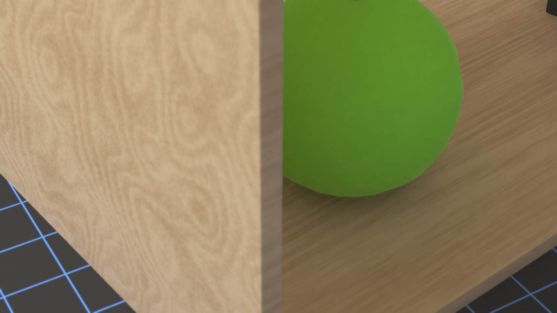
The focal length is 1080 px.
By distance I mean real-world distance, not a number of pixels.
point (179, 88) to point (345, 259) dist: 12 cm
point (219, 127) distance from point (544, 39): 26 cm
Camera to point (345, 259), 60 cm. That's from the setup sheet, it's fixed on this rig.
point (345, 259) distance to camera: 60 cm
